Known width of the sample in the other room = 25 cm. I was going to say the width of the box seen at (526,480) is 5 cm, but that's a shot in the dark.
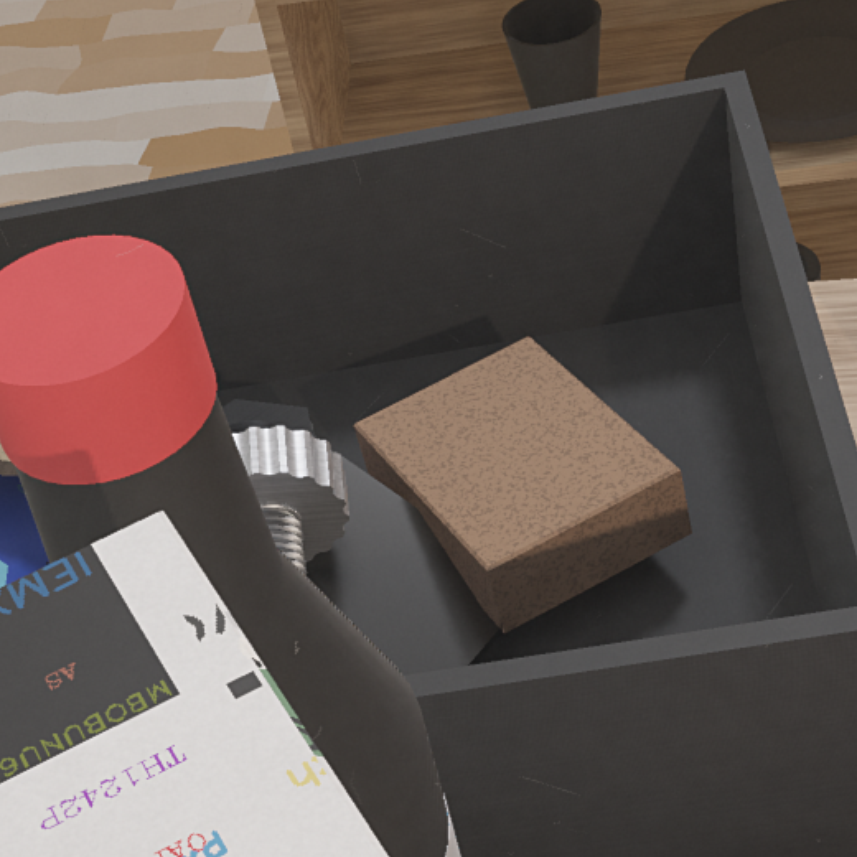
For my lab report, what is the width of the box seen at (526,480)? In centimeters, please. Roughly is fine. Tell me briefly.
Edge to edge, the box seen at (526,480) spans 6 cm.
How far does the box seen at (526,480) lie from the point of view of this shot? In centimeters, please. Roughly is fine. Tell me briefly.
The box seen at (526,480) has a depth from the camera of 51 cm.
